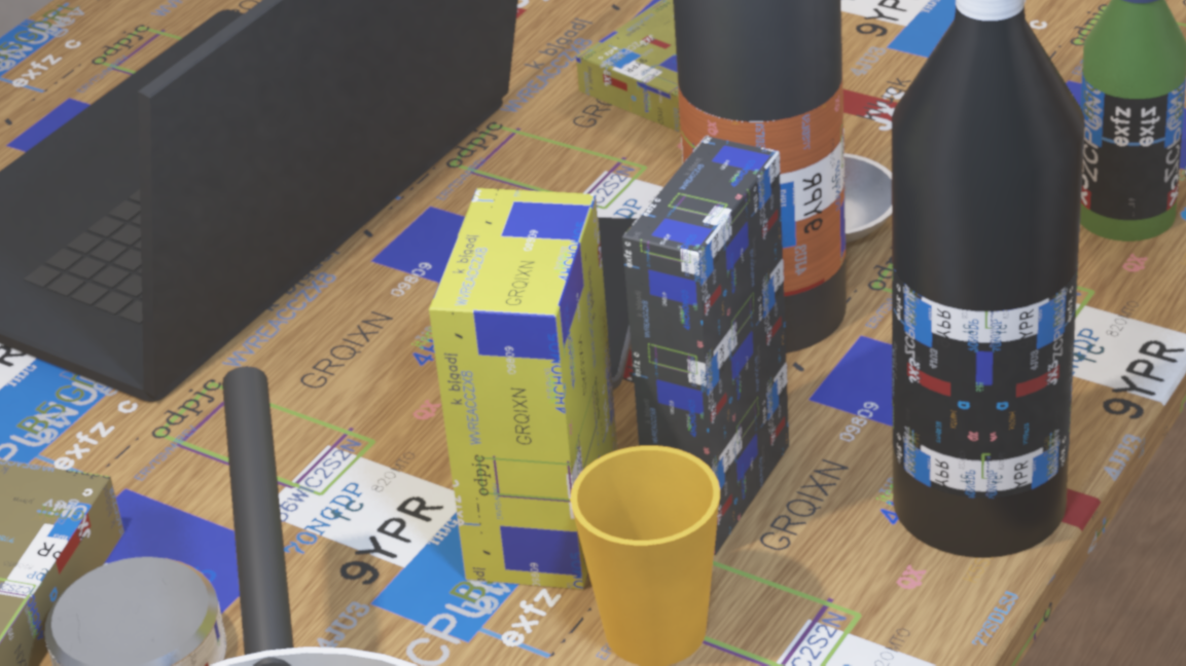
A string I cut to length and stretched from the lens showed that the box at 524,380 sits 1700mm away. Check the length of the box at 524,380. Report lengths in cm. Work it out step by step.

Distance from the camera ≈ 170.0 cm, as given
Edge pixels: (507, 190), (541, 585)
Span in the image = √((541 - 507)² + (585 - 190)²) = 396 px
Focal length ≈ 2570 px
Real span = distance from the camera · span in the image / focal length = 170.0 · 396 / 2570 = 26.2 cm
